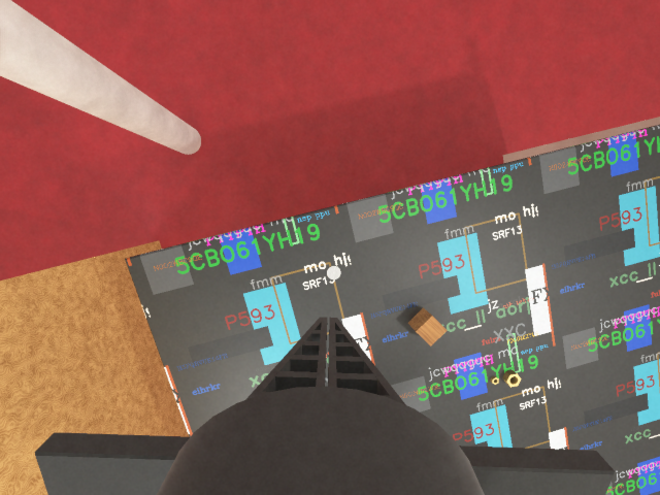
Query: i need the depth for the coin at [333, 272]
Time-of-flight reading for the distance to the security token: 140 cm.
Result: approximately 41 cm
